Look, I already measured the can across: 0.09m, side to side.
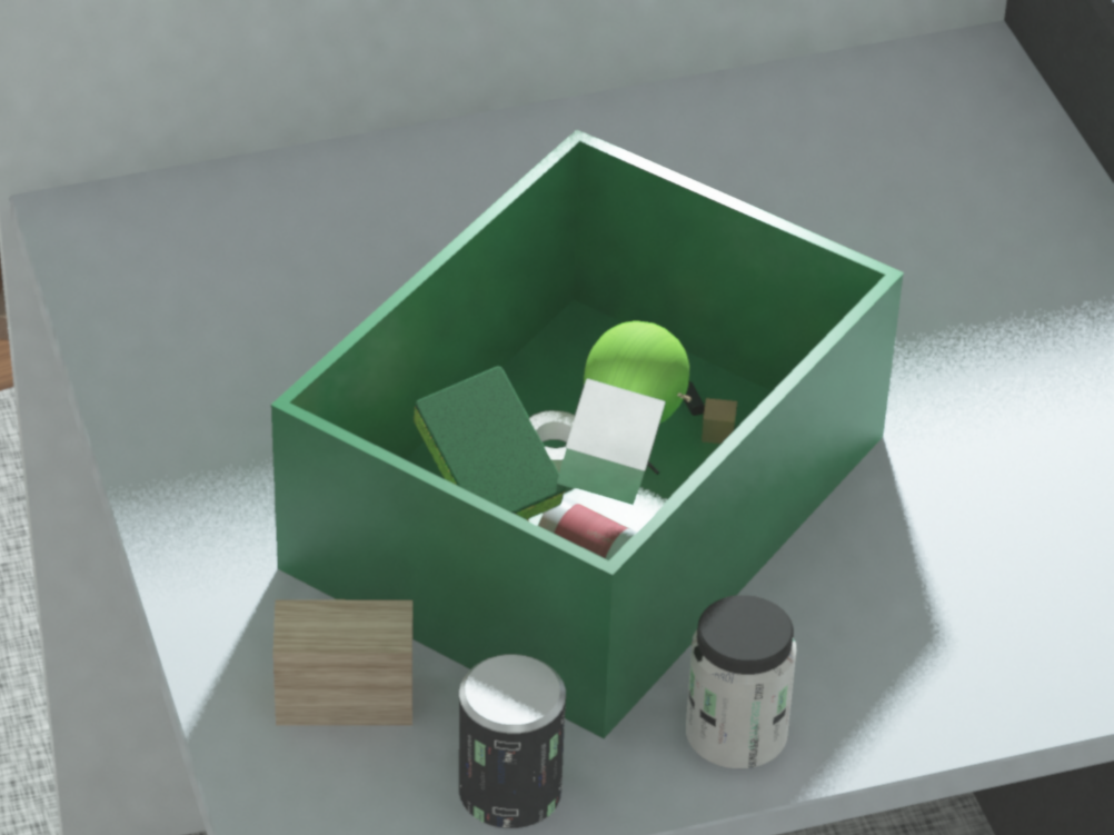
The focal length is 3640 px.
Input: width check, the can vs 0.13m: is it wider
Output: nope
